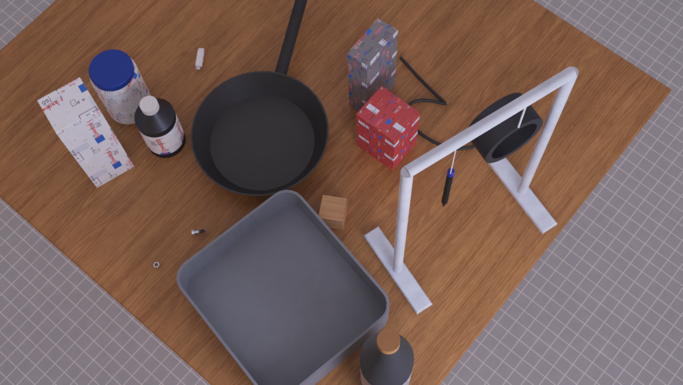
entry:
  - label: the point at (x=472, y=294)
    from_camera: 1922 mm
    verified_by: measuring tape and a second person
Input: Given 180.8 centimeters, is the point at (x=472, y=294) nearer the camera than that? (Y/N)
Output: N
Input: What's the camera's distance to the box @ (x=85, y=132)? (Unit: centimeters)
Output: The camera is 183.1 centimeters from the box @ (x=85, y=132).
